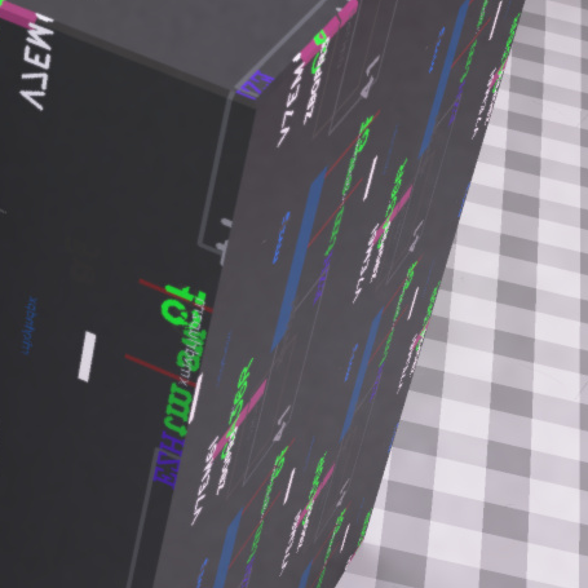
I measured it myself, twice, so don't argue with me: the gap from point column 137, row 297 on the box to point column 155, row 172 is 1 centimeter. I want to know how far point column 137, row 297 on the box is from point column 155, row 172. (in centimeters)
1 centimeter

